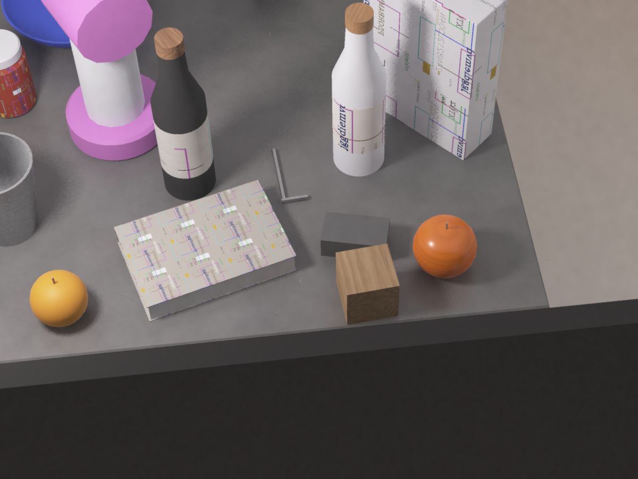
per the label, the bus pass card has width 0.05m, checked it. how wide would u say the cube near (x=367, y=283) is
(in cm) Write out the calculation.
Distance from the camera ≈ 141.8 cm
Edge pixels: (338, 289), (397, 278)
Size in pixels = sqrt((397 - 338)^2 + (289 - 278)^2) = 60 px
Focal length ≈ 1340 px
Physical size = distance from the camera * size in pixels / focal length = 141.8 * 60 / 1340 = 6.3 cm
